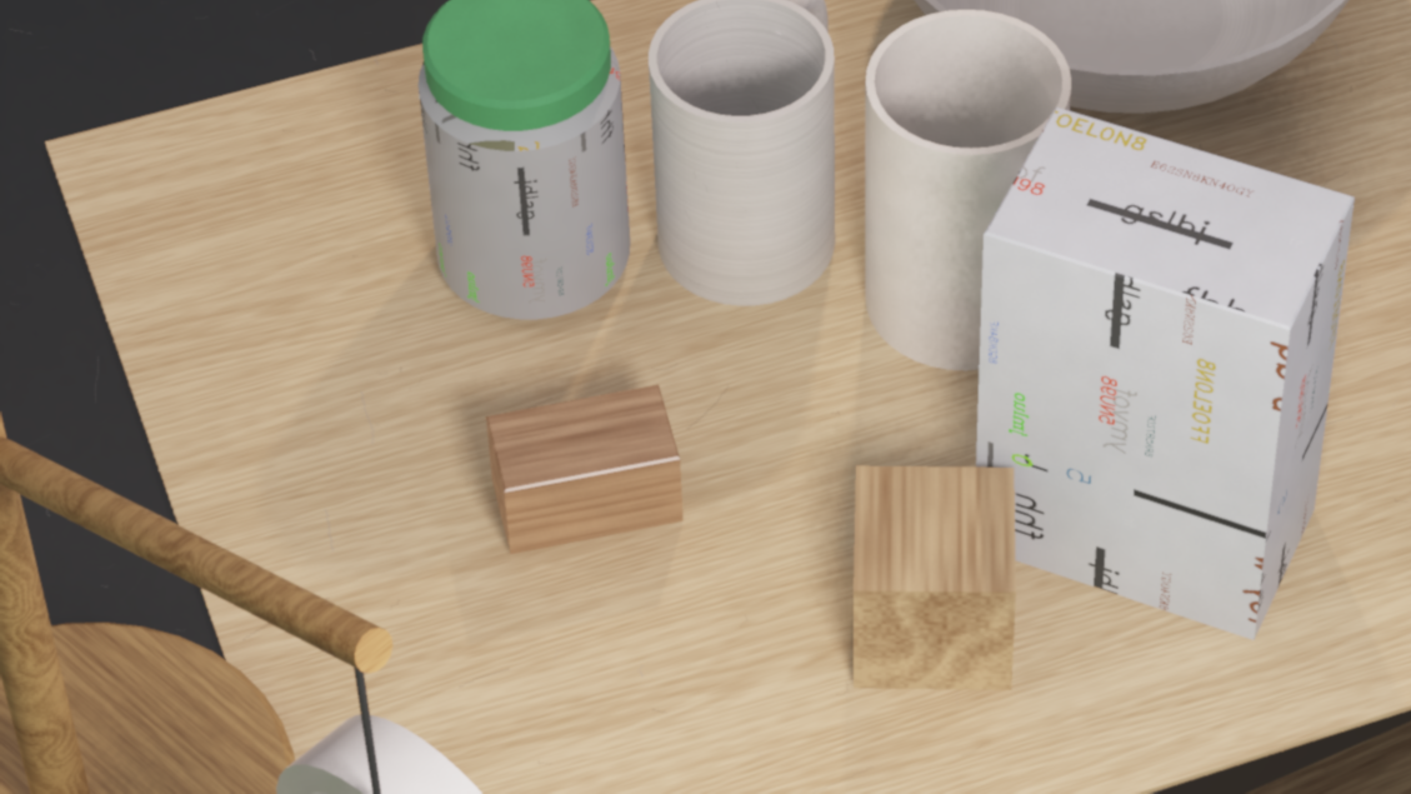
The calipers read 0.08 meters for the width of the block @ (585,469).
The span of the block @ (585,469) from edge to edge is 0.08 meters.
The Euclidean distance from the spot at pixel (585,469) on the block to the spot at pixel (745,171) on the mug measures 0.16 meters.
